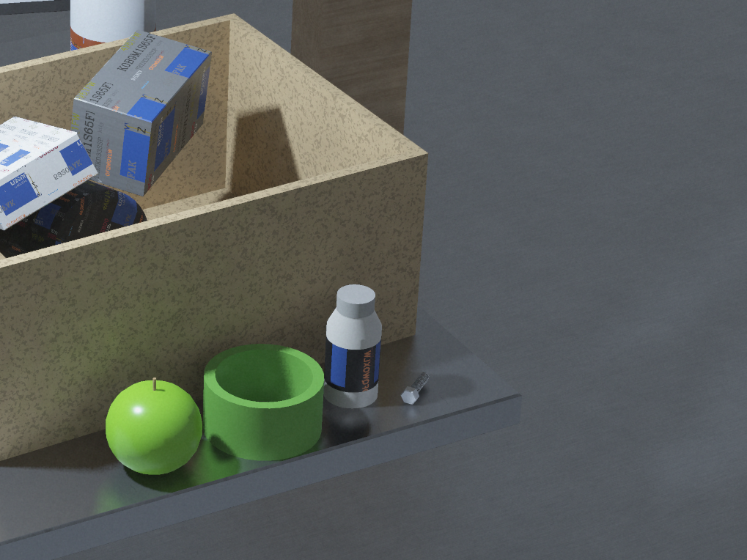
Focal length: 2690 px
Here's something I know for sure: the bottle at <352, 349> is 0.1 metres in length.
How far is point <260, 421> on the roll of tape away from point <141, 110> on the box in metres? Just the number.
0.28
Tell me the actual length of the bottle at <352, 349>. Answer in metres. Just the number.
0.1
